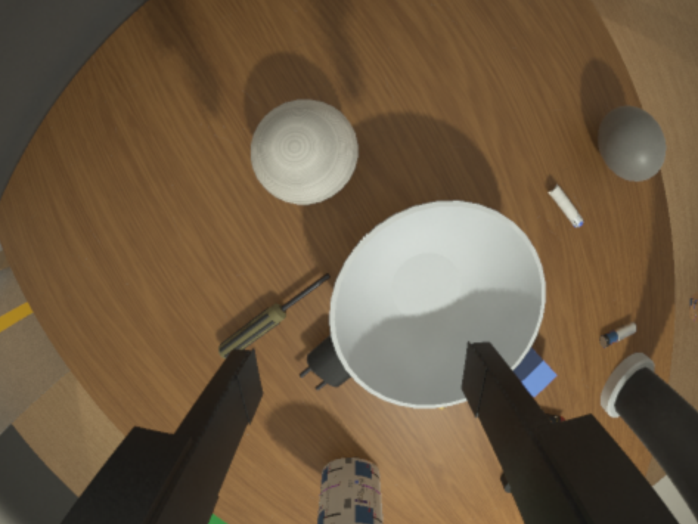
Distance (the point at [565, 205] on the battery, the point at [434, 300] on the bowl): 13.8 cm
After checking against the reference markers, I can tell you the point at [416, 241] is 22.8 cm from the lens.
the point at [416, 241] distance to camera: 22.8 cm
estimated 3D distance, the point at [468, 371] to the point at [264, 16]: 27.1 cm
